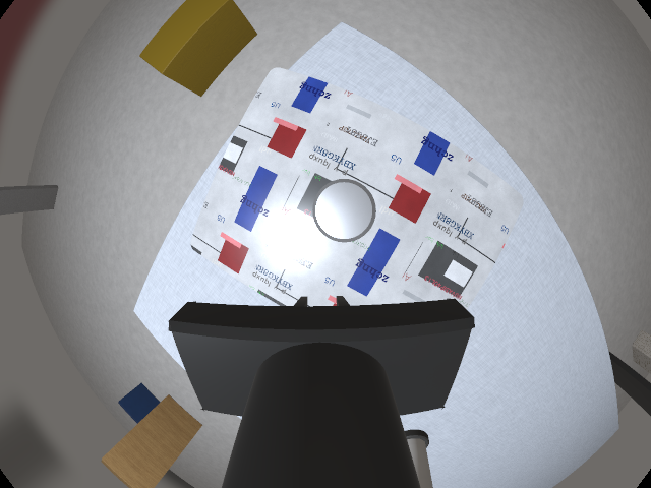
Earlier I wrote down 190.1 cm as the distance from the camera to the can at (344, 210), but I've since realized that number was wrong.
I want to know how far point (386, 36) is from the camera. 96.9 cm
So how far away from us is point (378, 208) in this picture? 35.9 cm
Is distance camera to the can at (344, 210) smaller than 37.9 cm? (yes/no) yes
